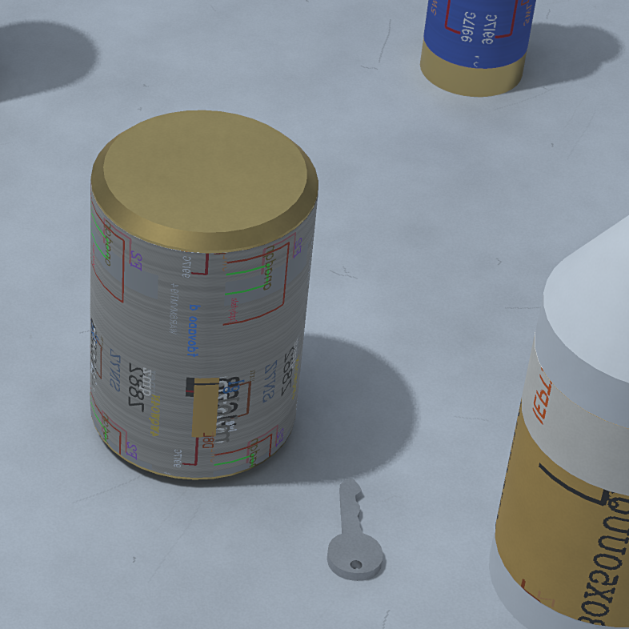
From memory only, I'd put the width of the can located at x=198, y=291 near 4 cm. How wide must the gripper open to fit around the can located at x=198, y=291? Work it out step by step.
Distance ≈ 64.3 cm
Edges: (91, 294), (307, 295)
Apparent size = √((307 - 91)² + (295 - 294)²) = 216 px
Focal length ≈ 1940 px
Physical size = distance · apparent size / focal length = 64.3 · 216 / 1940 = 7.2 cm
